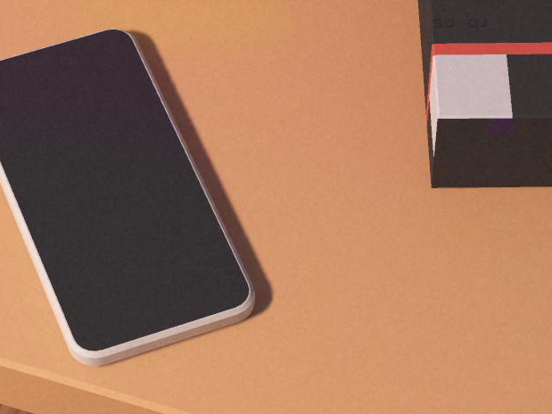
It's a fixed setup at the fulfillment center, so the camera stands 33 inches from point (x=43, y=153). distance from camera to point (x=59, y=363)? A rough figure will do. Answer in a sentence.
The camera is 31 inches from point (x=59, y=363).
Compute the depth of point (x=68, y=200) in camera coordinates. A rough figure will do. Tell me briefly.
33 inches from the camera.
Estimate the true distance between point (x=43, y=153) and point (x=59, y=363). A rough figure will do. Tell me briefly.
3 inches
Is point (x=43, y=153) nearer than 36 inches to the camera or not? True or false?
True.
